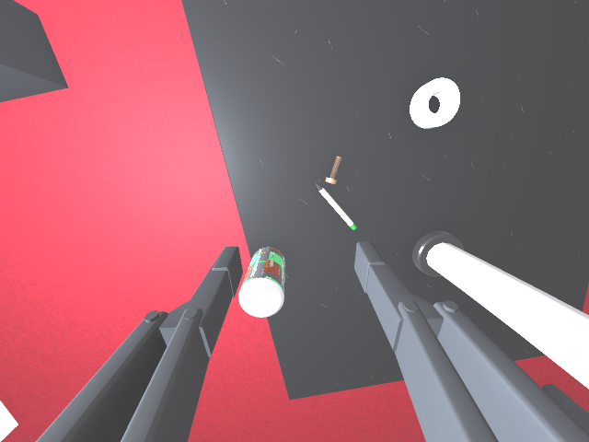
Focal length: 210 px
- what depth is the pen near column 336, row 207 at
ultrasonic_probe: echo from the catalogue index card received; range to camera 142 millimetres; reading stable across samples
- 384 millimetres
